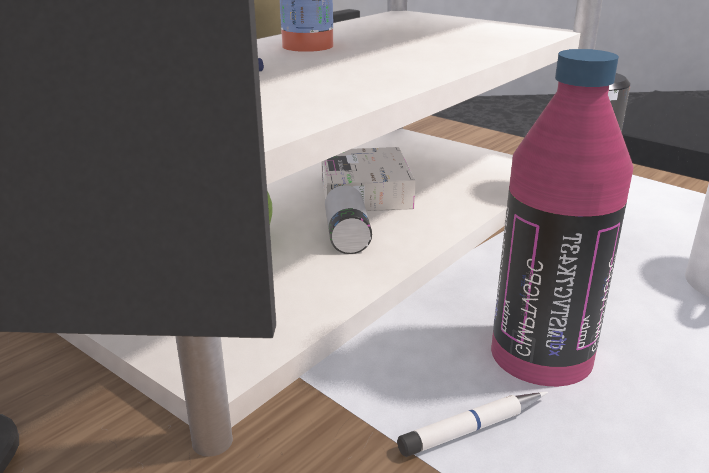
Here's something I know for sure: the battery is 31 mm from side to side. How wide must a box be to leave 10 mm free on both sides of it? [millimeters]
51 mm
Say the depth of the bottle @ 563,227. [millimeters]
360 mm
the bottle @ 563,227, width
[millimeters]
63 mm
